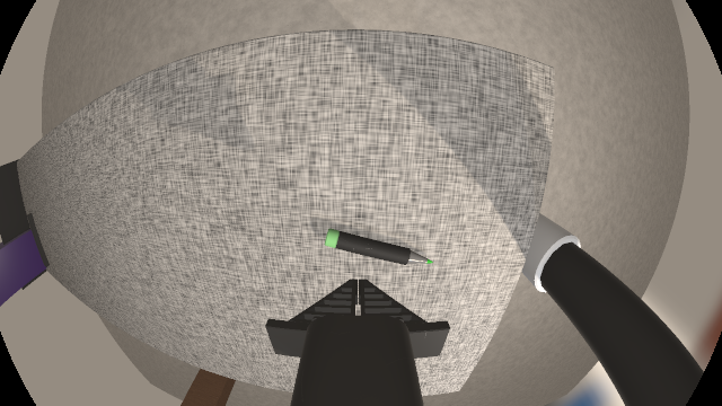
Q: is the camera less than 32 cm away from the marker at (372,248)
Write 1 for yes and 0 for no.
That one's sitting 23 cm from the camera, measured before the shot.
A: 1
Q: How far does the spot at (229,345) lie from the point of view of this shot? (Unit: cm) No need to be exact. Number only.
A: 32
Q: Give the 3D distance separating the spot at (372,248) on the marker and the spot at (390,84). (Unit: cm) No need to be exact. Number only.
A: 16
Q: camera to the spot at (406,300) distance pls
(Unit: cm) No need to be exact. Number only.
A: 27
